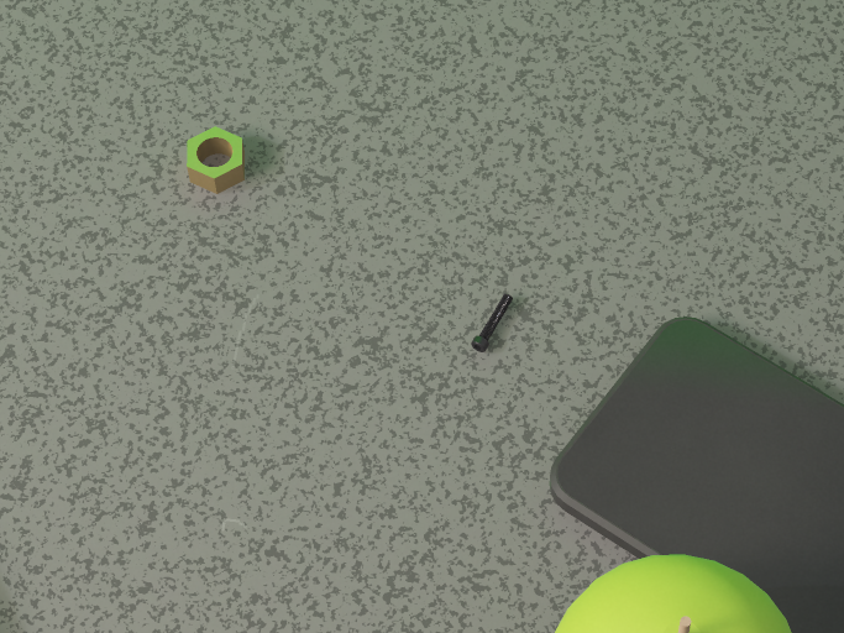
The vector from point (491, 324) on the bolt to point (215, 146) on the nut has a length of 10.1 cm.
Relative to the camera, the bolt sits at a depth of 63 cm.
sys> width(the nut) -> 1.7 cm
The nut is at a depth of 67.9 cm.
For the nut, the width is 1.7 cm.
